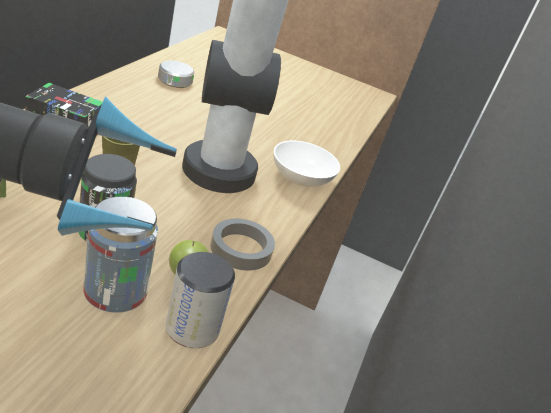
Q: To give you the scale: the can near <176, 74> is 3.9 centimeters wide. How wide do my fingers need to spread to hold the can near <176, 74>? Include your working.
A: True size ≈ 3.9 cm (as stated)
Answer: 3.9 cm
